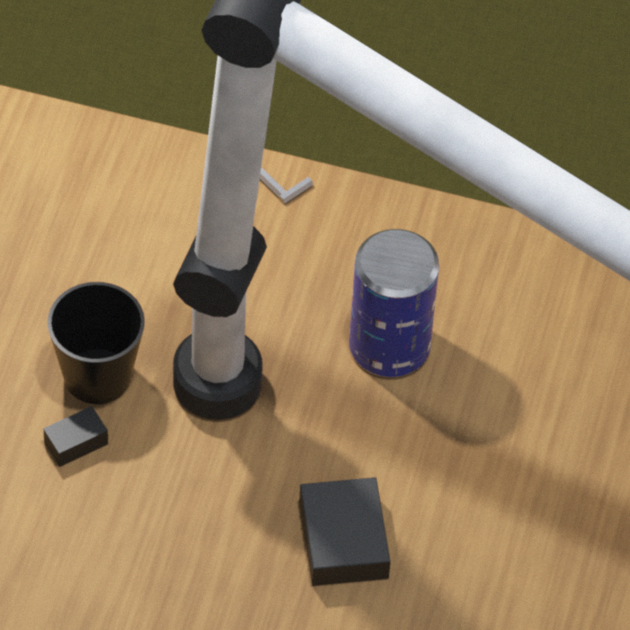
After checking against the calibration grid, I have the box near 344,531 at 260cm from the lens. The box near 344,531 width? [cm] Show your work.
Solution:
Depth = 260.0 cm (from the question)
Edge pixels: (305, 537), (384, 525)
Span in the image = sqrt((384 - 305)**2 + (537 - 525)**2) = 80 px
Focal length ~ 3790 px
Physical span = depth * span in the image / focal length = 260.0 * 80 / 3790 = 5.5 cm
